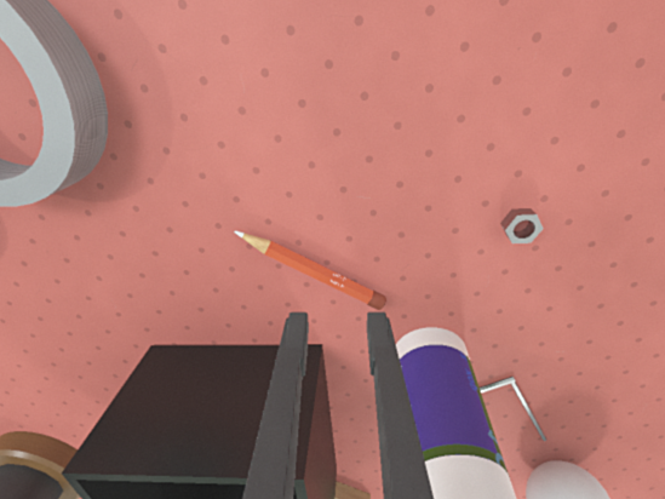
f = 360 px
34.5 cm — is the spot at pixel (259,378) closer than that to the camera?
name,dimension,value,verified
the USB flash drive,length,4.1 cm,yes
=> Yes
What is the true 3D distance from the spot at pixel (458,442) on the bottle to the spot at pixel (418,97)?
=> 15.7 cm
